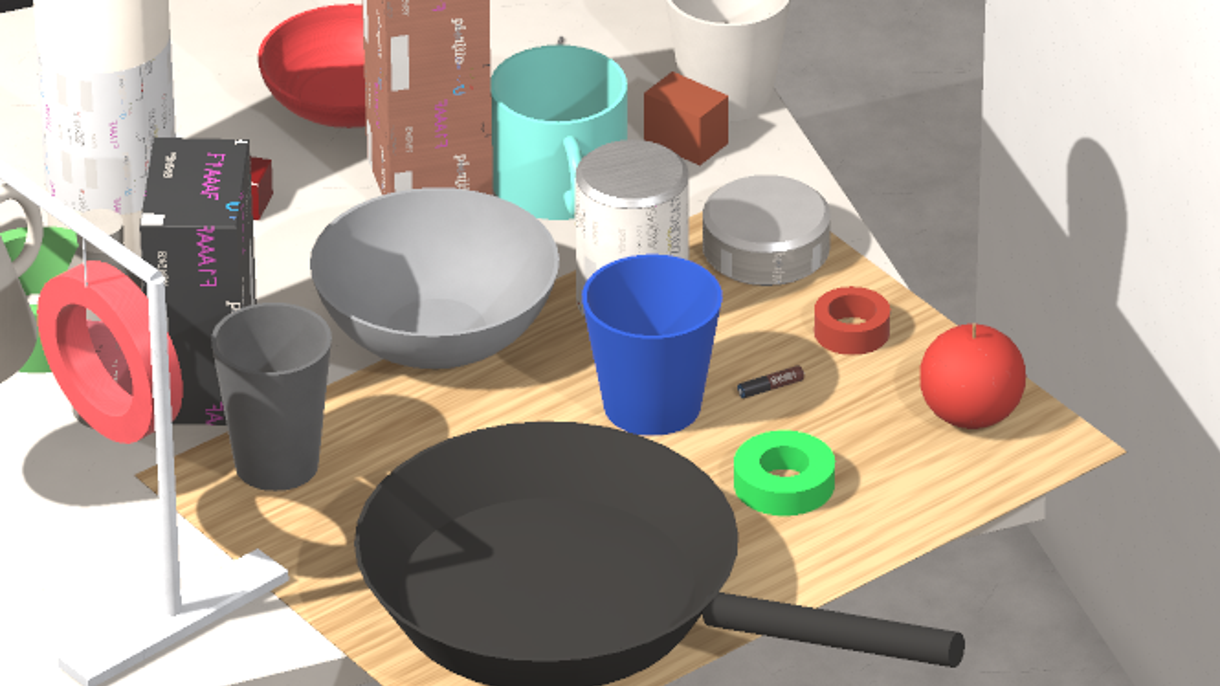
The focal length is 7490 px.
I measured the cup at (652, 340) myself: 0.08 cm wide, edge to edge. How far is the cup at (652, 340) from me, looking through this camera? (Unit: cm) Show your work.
0.08 cm can't be right, so I'll go by the picture.
Real size ≈ 7.7 cm
Endpoints: (591, 345), (712, 345)
Size in pixels = 712 − 591 = 121 px
Depth = focal length × real size ÷ size in pixels = 7490 × 7.7 ÷ 121 = 476.6 cm
